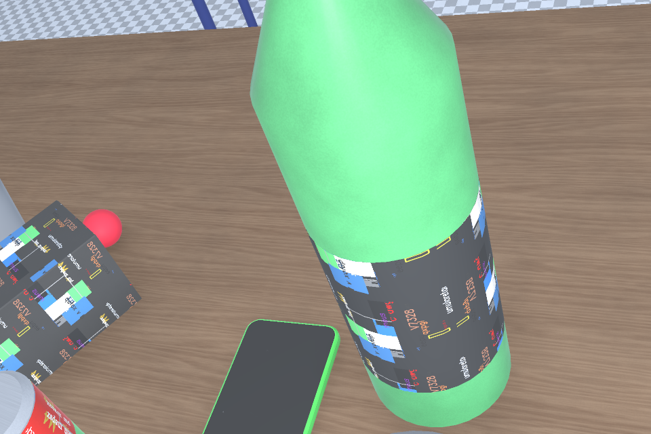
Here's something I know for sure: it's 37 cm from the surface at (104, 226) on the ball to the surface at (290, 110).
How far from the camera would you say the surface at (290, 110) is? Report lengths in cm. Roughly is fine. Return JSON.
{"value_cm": 29}

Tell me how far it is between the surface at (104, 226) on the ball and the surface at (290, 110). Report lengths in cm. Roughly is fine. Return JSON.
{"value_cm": 37}

